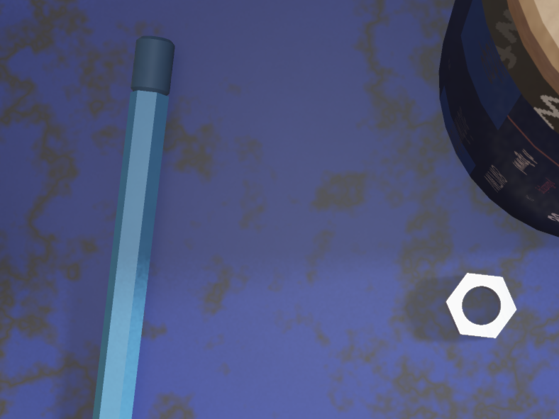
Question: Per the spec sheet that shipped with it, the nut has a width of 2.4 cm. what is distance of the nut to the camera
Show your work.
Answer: Actual size = 2.4 cm (your figure)
Edges: (445, 301), (516, 309)
Size in pixels = √((516 - 445)² + (309 - 301)²) = 71 px
Focal length ≈ 1430 px
Distance = focal length · actual size / size in pixels = 1430 · 2.4 / 71 = 48.3 cm
